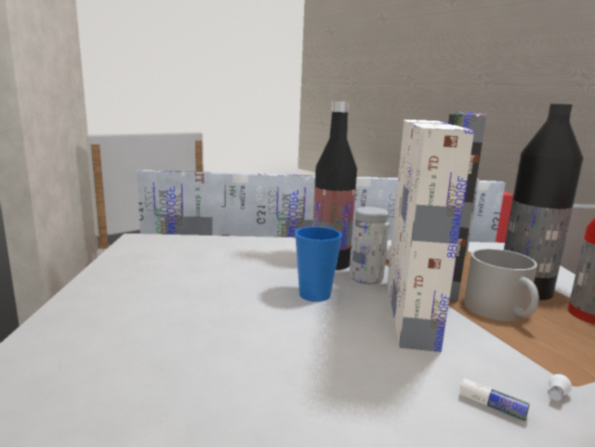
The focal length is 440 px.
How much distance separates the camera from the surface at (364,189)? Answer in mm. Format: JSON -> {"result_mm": 1122}
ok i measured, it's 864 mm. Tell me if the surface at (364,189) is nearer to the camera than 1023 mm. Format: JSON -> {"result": true}
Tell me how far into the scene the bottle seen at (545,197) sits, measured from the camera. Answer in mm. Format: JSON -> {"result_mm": 524}
